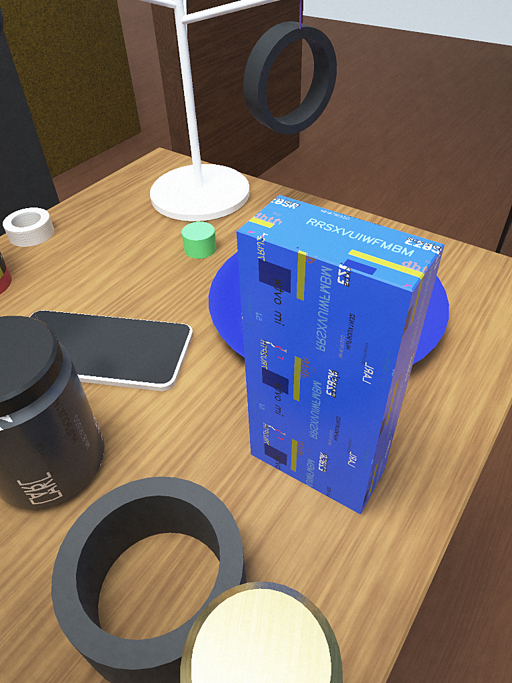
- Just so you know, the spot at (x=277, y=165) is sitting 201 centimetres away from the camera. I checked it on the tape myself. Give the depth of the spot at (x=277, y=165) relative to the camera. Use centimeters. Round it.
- From what you told me, 201 centimetres.
